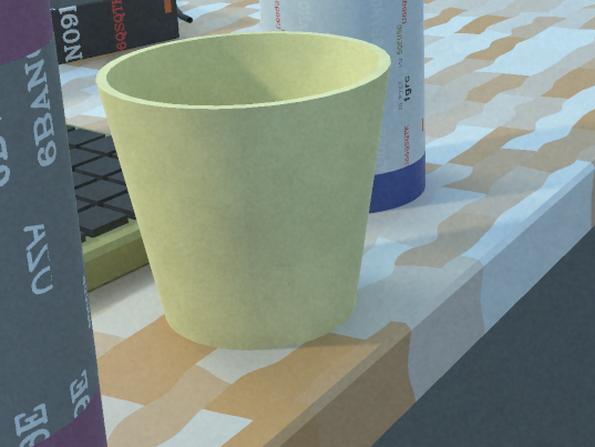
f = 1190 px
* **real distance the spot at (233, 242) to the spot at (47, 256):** 107 mm
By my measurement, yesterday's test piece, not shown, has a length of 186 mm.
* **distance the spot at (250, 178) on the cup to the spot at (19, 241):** 107 mm
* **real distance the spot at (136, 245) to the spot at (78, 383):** 162 mm
